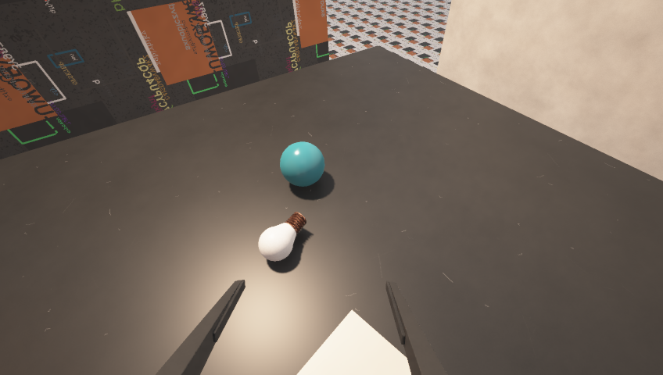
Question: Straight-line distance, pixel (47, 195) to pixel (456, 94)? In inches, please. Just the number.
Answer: 19.4

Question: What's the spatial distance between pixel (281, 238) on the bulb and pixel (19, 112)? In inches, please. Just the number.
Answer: 23.1

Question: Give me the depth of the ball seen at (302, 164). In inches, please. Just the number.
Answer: 10

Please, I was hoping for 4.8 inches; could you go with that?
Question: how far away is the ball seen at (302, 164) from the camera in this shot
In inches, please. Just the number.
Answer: 10

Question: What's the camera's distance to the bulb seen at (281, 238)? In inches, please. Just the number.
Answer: 8.4

